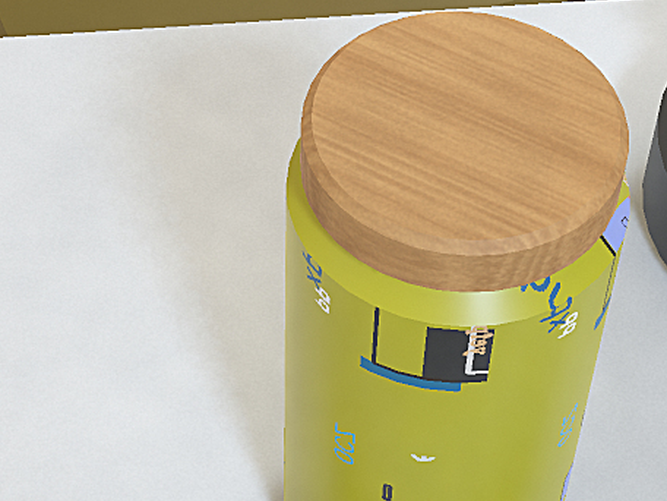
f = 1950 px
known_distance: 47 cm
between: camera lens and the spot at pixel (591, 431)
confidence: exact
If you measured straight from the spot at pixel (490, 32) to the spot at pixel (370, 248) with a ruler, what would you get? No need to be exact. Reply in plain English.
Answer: 5 cm
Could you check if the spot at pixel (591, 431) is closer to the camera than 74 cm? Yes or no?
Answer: yes
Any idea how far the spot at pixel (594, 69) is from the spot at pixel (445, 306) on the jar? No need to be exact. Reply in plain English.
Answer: It comes to 5 cm.
